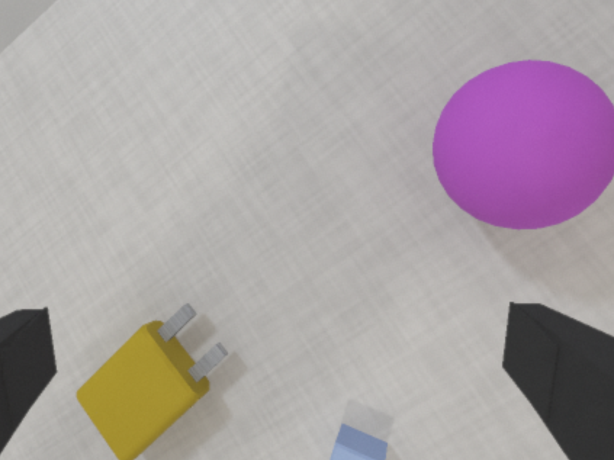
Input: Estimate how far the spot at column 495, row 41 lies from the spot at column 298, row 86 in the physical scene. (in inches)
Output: 3 inches
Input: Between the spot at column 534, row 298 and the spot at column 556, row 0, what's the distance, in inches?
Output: 5 inches
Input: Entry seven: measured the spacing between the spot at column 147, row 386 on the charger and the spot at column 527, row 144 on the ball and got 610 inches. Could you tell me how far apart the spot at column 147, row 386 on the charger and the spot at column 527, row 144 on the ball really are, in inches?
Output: 610 inches can't be right. It looks like about 7 inches.
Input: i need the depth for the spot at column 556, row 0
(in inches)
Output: 7 inches
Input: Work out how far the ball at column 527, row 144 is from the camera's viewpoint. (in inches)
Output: 5 inches
